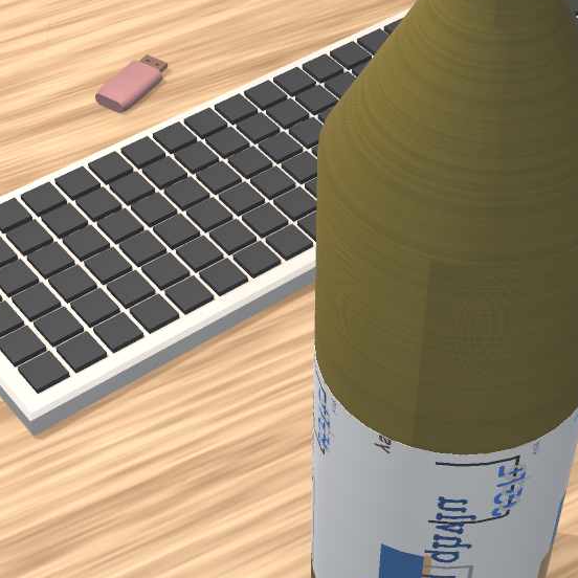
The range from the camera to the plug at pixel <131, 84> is 31 inches.
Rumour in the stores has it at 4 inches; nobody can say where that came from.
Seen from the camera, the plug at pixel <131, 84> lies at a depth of 31 inches.
